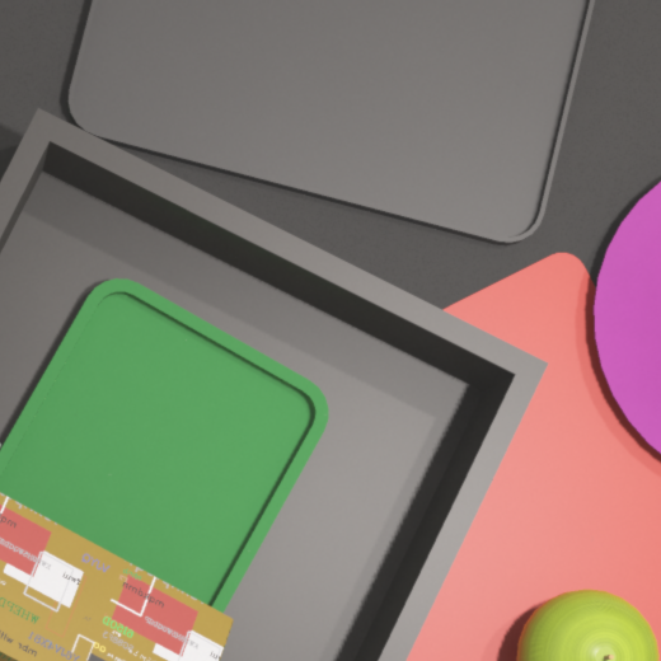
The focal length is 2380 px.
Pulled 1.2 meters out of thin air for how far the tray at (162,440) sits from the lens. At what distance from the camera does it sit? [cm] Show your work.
Actual span ~ 14.9 cm
Endpoints: (43, 373), (281, 505)
Span in pixels = sqrt((281 - 43)**2 + (505 - 373)**2) = 272 px
Distance = focal length * actual span / span in pixels = 2380 * 14.9 / 272 = 130.4 cm
